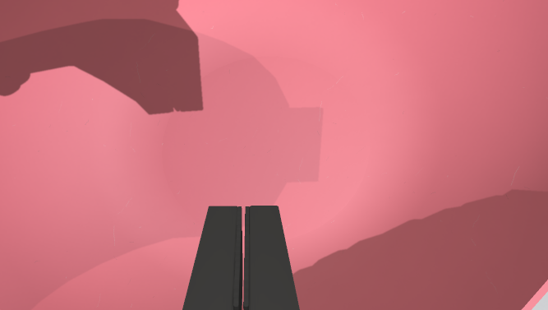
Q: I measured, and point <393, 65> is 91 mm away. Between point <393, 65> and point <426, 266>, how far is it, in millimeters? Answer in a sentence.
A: The segment joining point <426, 266> and point <393, 65> has a length of 52 mm.
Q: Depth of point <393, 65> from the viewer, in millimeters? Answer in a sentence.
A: The z-distance from the camera to point <393, 65> is 91 mm.
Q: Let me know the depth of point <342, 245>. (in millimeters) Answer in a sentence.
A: The depth of point <342, 245> is 114 mm.
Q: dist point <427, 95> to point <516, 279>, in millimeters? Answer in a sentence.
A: Between point <427, 95> and point <516, 279>, the distance is 45 mm.
